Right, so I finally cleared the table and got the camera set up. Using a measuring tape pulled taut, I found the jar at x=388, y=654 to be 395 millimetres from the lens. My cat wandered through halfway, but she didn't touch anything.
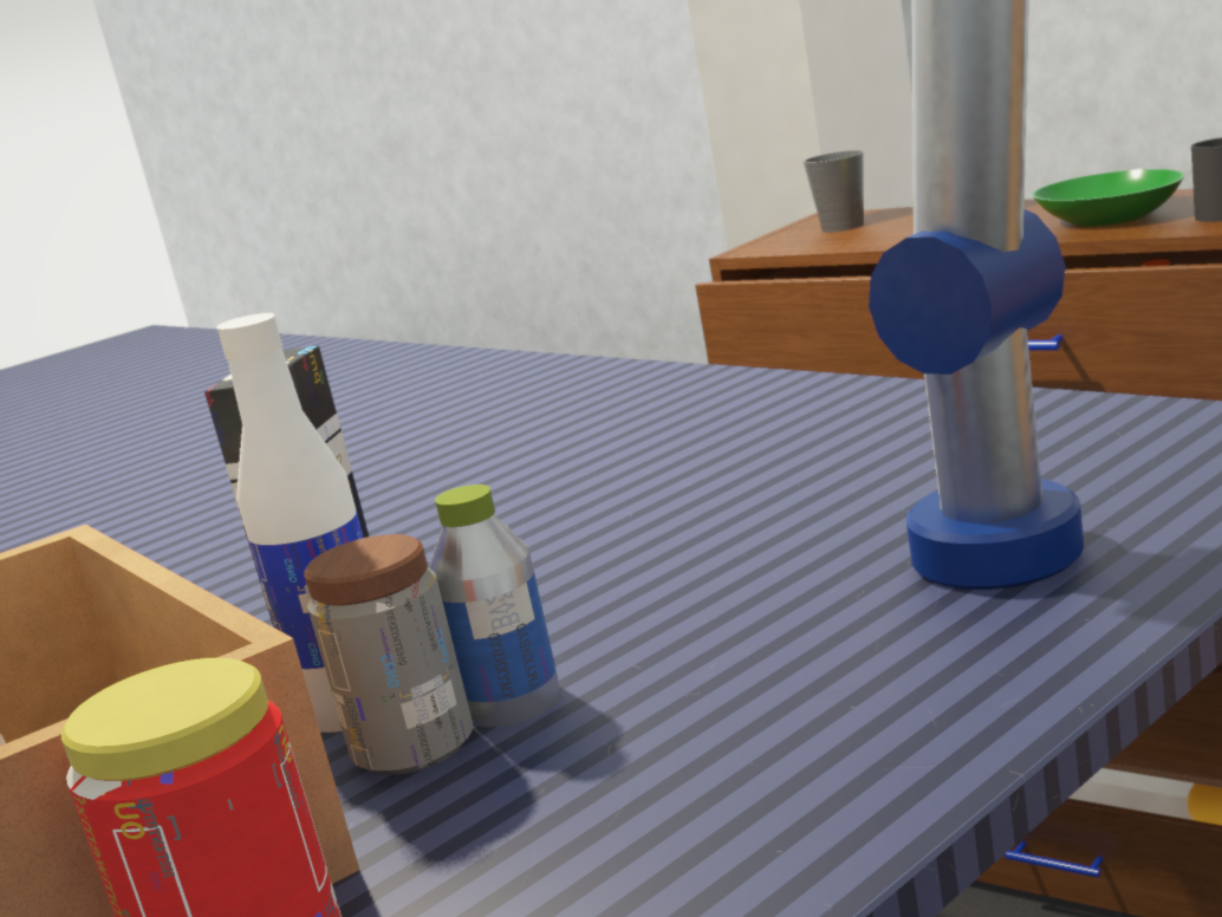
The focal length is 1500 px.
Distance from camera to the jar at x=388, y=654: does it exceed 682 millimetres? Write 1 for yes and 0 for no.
0
